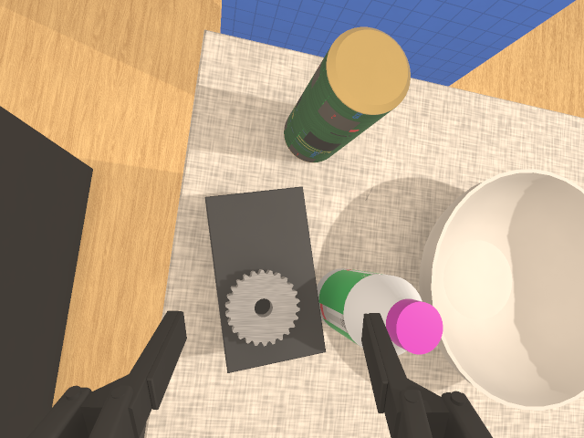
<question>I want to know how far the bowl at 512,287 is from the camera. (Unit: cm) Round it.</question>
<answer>37</answer>
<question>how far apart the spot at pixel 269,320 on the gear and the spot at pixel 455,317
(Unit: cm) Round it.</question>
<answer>20</answer>
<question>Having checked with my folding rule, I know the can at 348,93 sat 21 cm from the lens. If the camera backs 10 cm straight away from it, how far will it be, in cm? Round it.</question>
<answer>31</answer>
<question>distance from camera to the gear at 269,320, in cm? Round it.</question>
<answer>26</answer>
